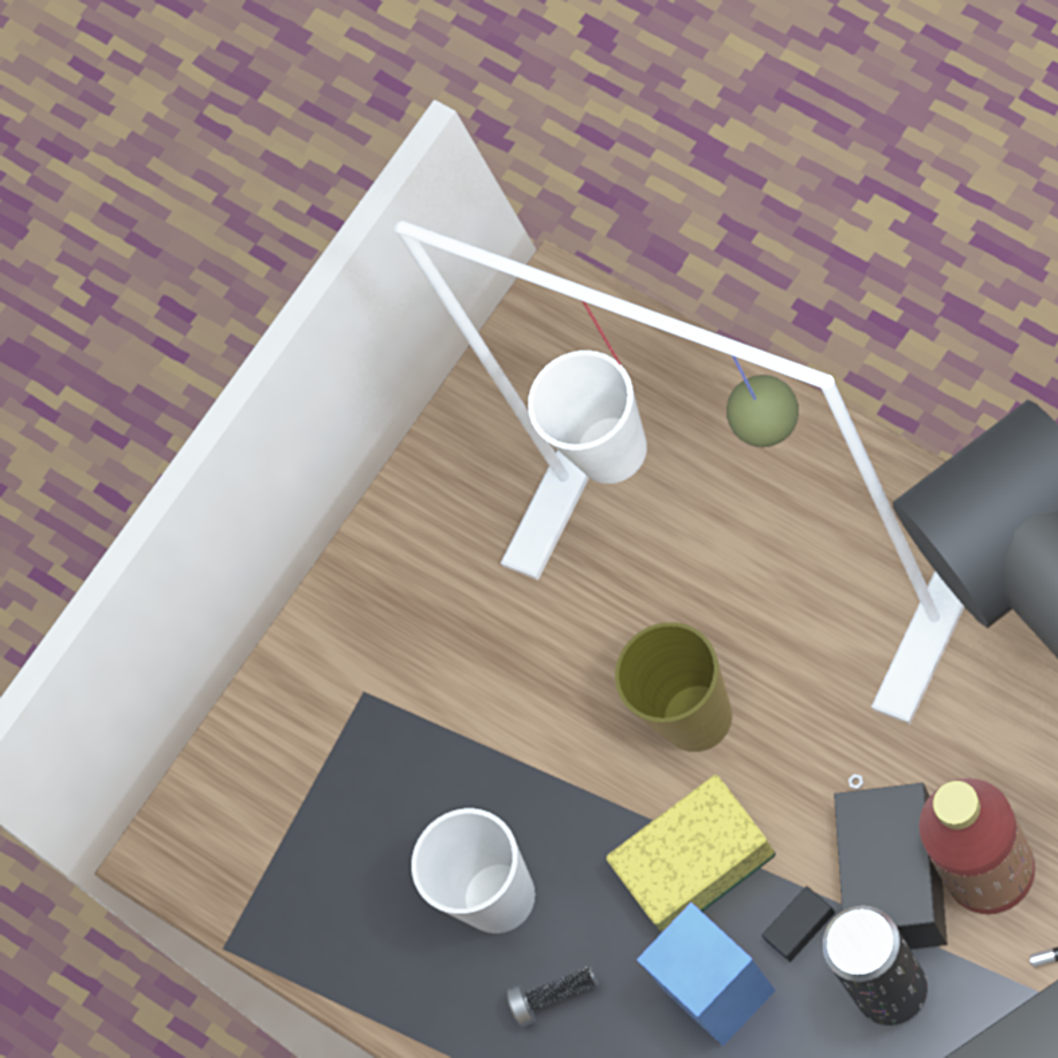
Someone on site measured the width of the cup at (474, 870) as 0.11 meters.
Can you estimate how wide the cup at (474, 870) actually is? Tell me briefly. Measured across, the cup at (474, 870) comes to 0.11 meters.
